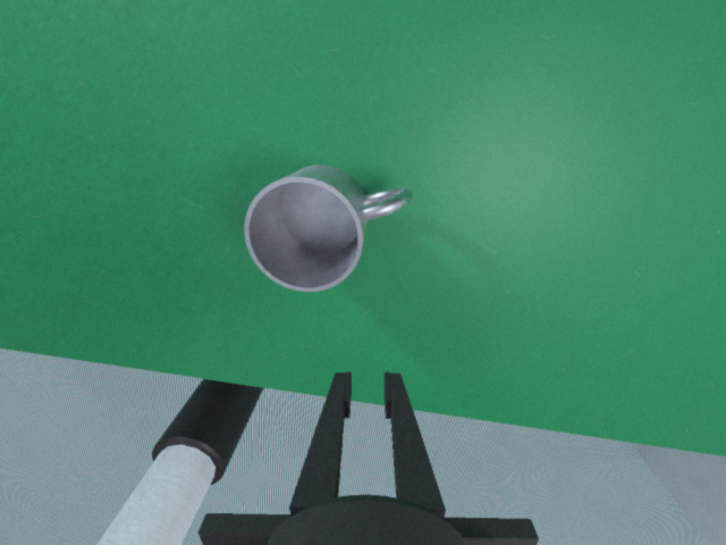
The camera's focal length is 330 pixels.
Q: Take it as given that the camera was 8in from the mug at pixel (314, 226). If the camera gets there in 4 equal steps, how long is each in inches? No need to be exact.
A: 2in
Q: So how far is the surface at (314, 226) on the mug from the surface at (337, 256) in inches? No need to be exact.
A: 1in
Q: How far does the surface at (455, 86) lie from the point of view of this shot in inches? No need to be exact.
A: 7in
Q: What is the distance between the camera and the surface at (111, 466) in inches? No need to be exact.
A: 52in
